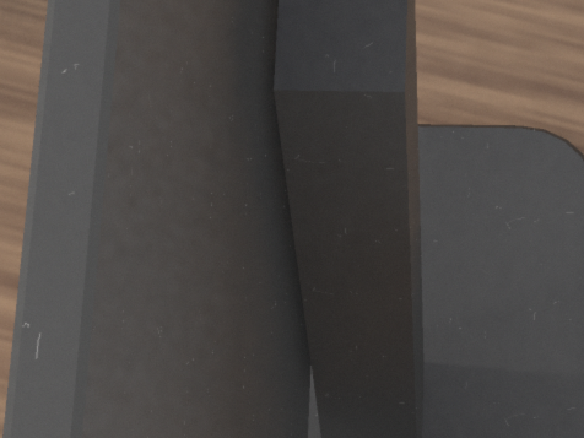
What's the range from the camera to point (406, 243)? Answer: About 514 millimetres.
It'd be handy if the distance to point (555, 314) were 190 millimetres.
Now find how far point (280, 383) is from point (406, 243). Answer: 42 millimetres or so.
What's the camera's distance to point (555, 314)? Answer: About 724 millimetres.
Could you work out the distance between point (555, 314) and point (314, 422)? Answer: My estimate is 81 millimetres.
